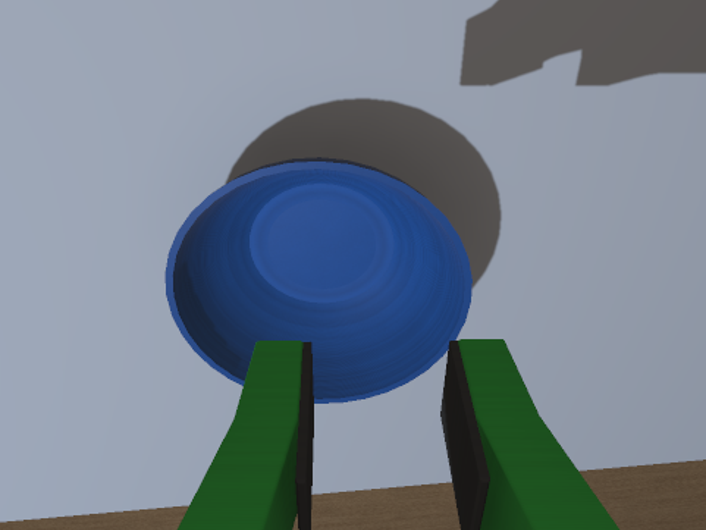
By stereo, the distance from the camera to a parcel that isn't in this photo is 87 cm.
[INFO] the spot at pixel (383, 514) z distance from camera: 194.7 cm
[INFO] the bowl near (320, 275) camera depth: 29.6 cm
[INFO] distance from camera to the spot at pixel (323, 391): 29.3 cm
